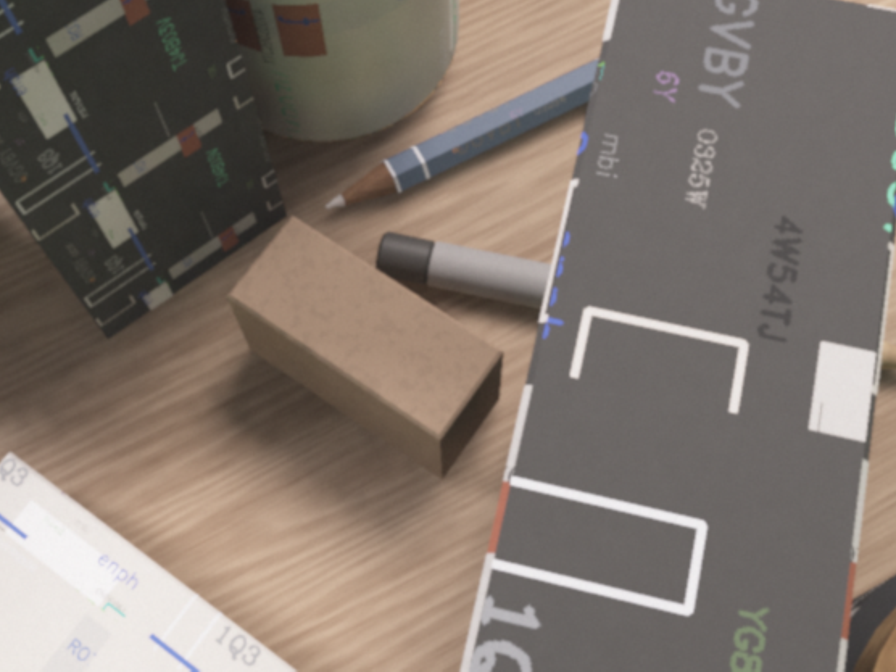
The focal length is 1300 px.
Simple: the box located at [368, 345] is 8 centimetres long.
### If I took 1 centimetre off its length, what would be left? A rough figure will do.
7 centimetres

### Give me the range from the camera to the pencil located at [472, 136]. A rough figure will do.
roughly 41 centimetres

